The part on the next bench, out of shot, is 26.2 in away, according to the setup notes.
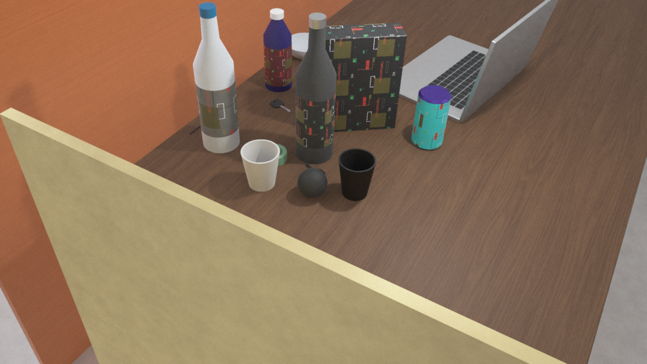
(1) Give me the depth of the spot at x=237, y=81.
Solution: roughly 76.3 in
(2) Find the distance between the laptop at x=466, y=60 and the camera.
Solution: roughly 59.4 in
